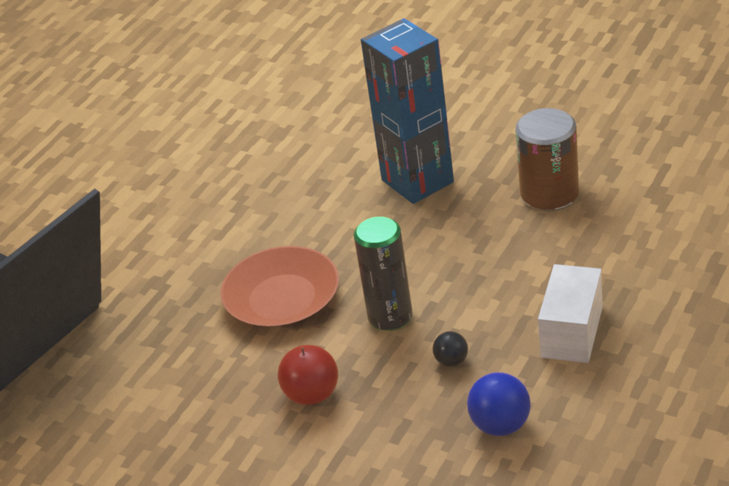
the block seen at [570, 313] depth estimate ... 5.3 feet
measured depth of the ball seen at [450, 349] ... 5.3 feet
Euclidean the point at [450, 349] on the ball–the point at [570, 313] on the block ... 0.5 feet
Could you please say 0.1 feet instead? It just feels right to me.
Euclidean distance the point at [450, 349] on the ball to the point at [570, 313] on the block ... 0.5 feet
